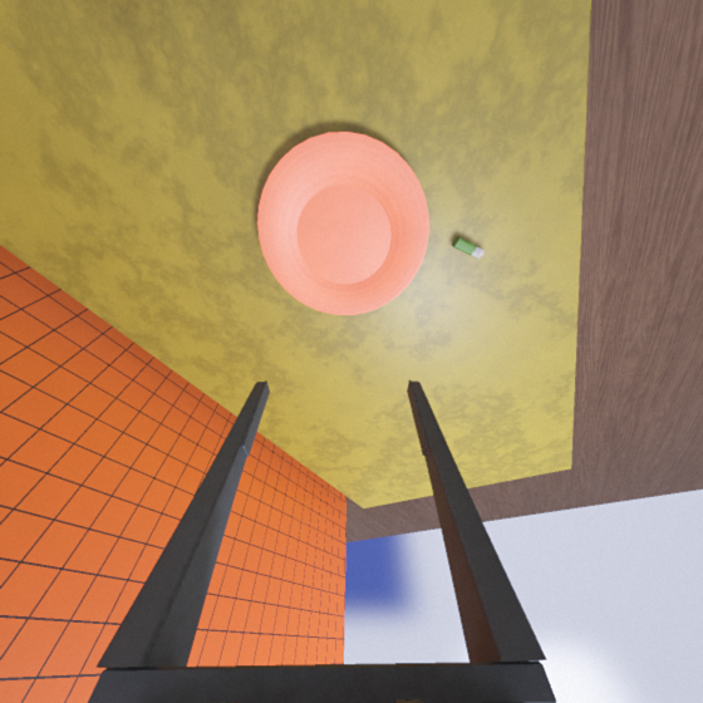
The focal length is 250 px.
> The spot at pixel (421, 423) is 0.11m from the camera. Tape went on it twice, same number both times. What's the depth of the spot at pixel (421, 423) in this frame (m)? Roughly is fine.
0.11
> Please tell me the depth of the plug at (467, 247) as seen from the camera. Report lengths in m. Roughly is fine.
0.33
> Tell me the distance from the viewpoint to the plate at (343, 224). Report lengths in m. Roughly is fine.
0.32
